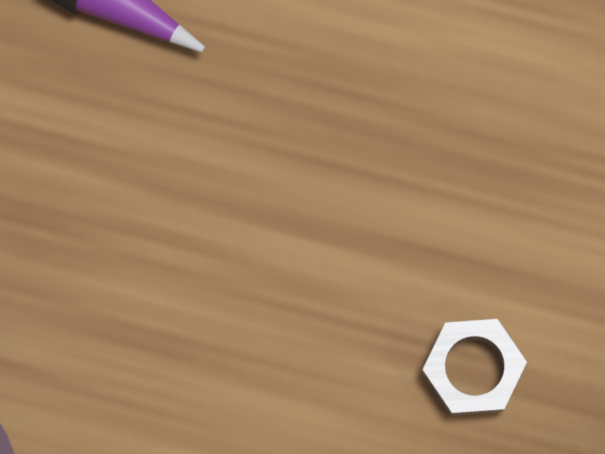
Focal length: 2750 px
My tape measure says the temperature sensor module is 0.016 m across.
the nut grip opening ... 0.019 m
